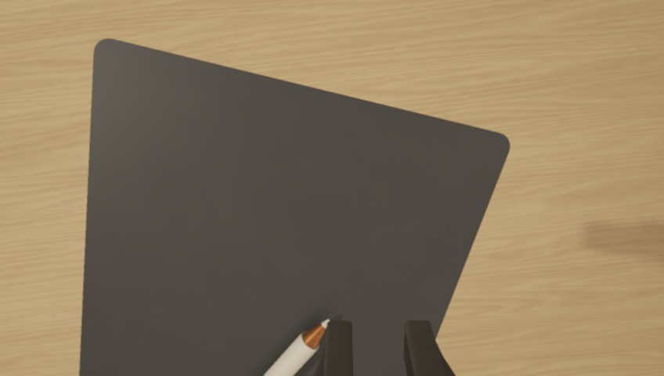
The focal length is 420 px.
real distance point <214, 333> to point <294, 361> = 0.063 m
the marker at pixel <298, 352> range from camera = 0.298 m
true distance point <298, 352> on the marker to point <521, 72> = 0.232 m
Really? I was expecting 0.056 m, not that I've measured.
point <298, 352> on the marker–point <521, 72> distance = 0.232 m
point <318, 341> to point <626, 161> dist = 0.232 m
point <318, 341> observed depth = 0.298 m
